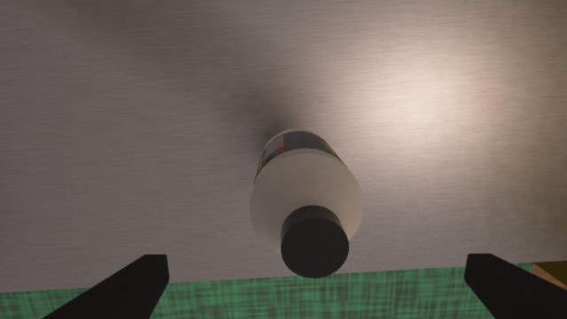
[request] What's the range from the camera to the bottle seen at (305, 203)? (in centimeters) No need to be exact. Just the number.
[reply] 14
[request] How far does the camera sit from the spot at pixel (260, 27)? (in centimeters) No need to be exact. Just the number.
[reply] 22
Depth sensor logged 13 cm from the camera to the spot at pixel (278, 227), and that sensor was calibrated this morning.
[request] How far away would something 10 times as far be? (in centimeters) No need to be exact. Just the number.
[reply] 130
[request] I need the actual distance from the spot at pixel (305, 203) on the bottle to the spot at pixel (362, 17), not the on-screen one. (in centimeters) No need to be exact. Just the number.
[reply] 15
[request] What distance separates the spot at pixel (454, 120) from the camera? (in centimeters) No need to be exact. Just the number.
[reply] 23
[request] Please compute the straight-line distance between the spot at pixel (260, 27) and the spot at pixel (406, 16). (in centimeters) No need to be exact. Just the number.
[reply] 11
